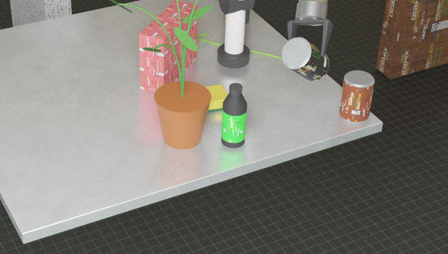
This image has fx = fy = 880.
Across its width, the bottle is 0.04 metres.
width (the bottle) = 0.04 metres.
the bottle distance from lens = 1.51 metres.
